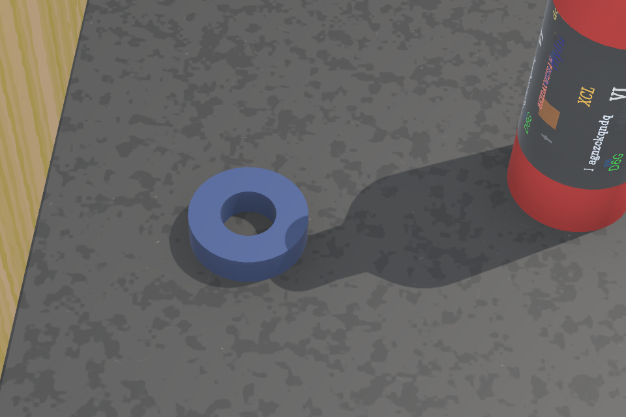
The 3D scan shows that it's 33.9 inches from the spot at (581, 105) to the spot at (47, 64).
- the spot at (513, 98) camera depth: 32.6 inches
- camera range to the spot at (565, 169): 28.5 inches
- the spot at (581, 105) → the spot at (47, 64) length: 33.9 inches
